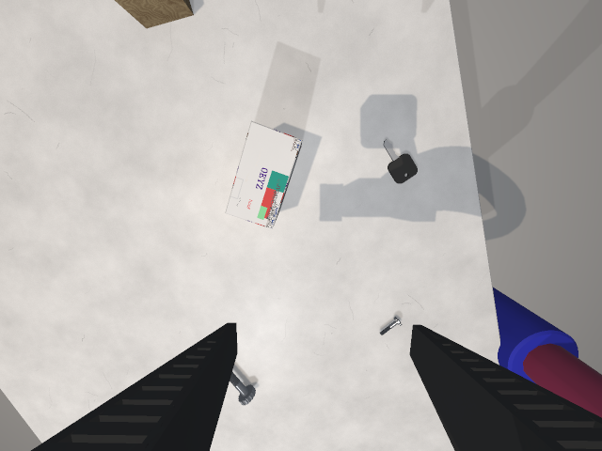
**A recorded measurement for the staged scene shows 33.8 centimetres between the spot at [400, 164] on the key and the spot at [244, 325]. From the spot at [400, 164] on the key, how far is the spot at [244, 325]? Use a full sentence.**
From the spot at [400, 164] on the key to the spot at [244, 325] it is 33.8 centimetres.

